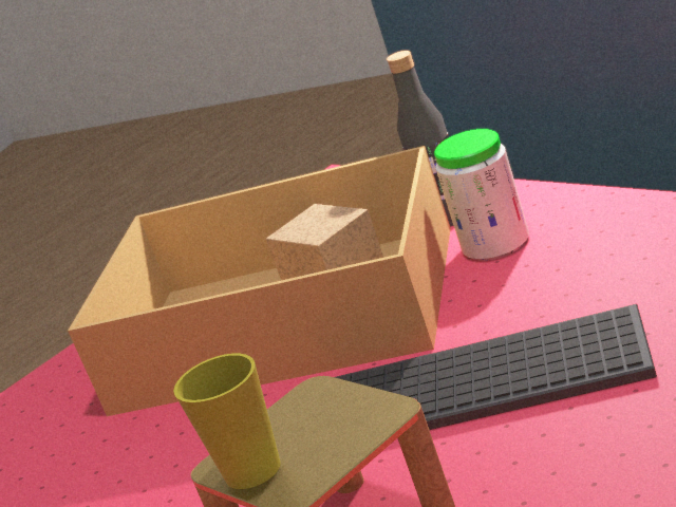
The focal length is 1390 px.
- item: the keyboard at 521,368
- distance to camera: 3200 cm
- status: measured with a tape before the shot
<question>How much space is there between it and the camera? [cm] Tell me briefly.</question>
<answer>Roughly 140.7 cm. The 3200 cm figure must have the wrong number or unit.</answer>
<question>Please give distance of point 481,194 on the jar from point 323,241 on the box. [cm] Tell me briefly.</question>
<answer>They're about 19.4 cm apart.</answer>
